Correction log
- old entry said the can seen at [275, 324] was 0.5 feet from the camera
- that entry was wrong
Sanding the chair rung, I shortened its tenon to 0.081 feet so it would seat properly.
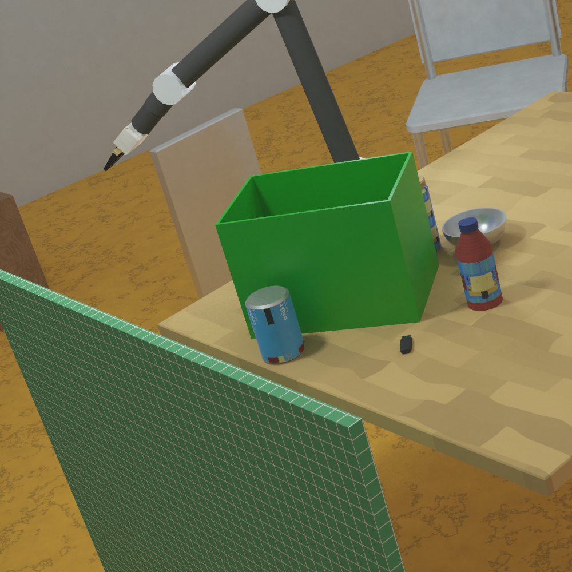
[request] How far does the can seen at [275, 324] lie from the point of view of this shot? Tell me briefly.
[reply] The distance from the camera to the can seen at [275, 324] is 6.3 feet.
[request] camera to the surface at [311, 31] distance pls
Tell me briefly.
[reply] The z-distance from the camera to the surface at [311, 31] is 18.4 feet.
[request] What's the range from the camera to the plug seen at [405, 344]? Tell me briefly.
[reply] The camera sees the plug seen at [405, 344] at a depth of 6.2 feet.
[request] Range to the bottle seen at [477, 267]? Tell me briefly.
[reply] The bottle seen at [477, 267] sits 6.2 feet from the camera.
